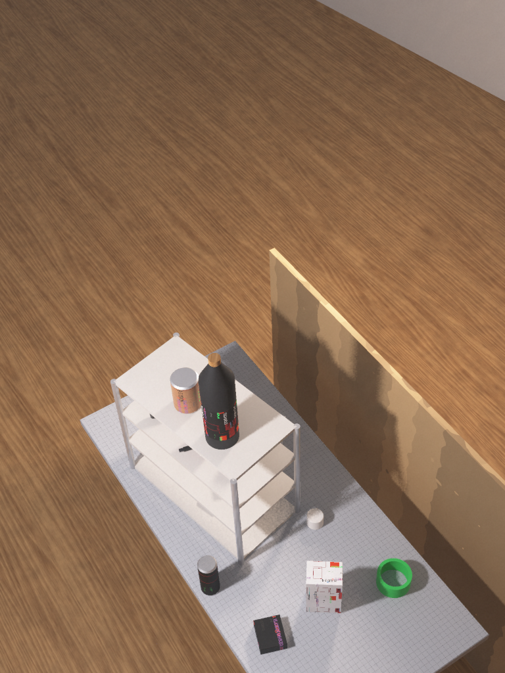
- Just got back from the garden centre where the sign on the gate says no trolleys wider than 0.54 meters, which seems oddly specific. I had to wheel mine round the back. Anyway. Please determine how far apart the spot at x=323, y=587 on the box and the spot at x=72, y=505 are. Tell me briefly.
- Estimated: 1.4 meters.
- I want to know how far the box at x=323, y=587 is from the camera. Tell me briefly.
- Roughly 2.52 meters.
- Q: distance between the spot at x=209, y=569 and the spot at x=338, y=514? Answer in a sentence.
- The distance is about 0.45 meters.
